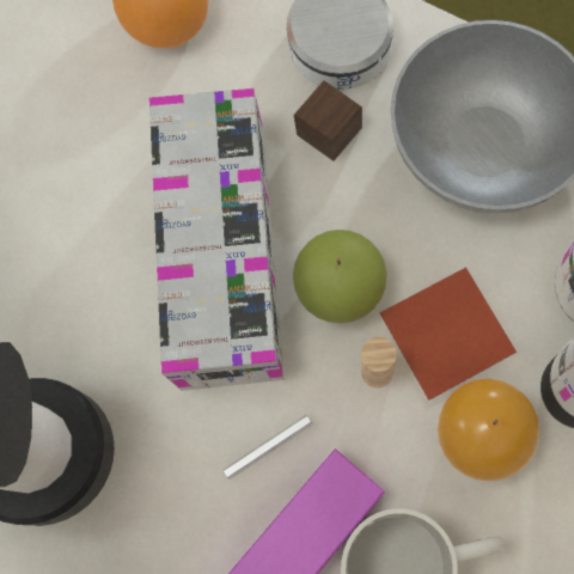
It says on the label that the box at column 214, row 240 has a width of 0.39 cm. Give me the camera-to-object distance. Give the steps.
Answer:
0.39 cm can't be right, so I'll go by the picture.
Physical span ≈ 8.0 cm
Edges: (156, 244), (271, 234)
Span in pixels = √((271 - 156)² + (244 - 234)²) = 115 px
Focal length ≈ 920 px
Distance = focal length × physical span / span in pixels = 920 × 8.0 / 115 = 64.0 cm
